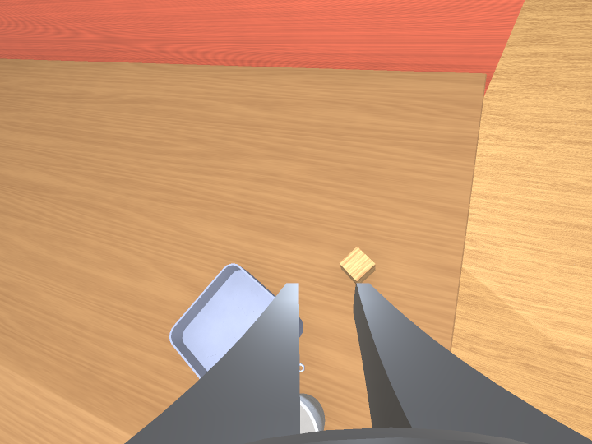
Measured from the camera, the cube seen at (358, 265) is 0.411m away.
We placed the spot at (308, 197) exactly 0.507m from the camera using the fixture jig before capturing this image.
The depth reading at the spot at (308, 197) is 0.507m.
